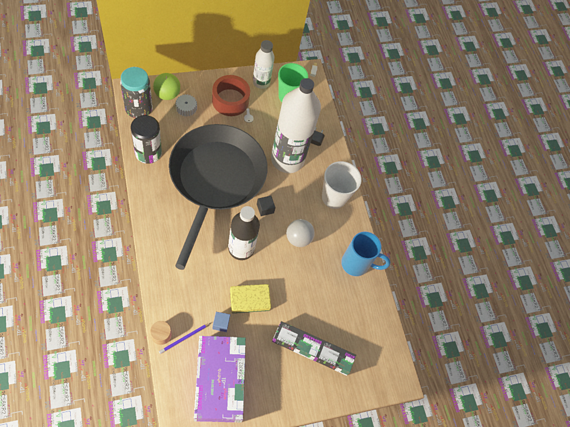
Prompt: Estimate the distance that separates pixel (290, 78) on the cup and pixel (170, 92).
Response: A string stretched from pixel (290, 78) on the cup to pixel (170, 92) would measure 0.3 m.

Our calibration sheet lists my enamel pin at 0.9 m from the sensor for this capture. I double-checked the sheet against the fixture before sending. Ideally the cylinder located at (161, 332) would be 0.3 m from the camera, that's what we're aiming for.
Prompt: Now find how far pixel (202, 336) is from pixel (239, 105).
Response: A straight line from pixel (239, 105) to pixel (202, 336) would be 0.6 m long.

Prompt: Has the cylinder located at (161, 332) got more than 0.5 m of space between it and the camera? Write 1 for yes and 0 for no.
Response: 1

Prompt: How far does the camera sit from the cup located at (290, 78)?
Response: The distance from the camera to the cup located at (290, 78) is 1.7 m.

